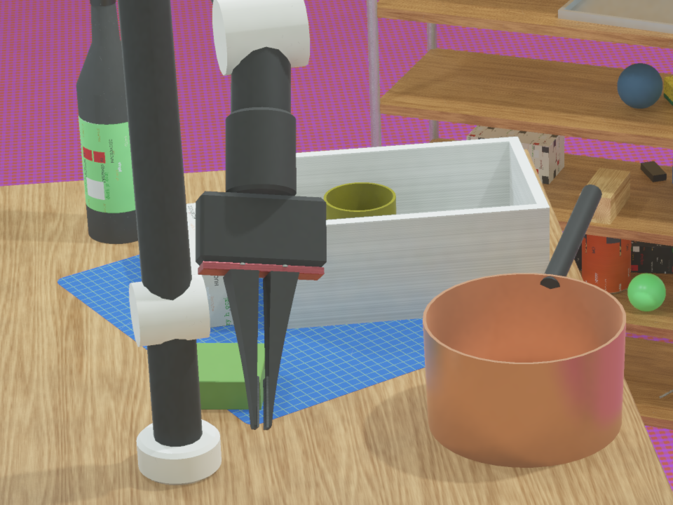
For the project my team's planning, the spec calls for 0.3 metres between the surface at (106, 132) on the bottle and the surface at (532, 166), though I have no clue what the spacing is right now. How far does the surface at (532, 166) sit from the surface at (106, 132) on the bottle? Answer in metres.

0.6 metres.

